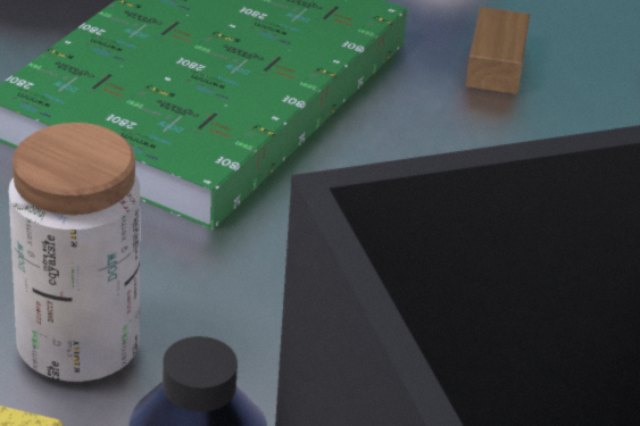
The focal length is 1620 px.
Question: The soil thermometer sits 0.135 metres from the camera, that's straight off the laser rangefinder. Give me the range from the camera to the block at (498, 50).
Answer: about 1.031 metres

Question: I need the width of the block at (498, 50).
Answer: about 0.033 metres

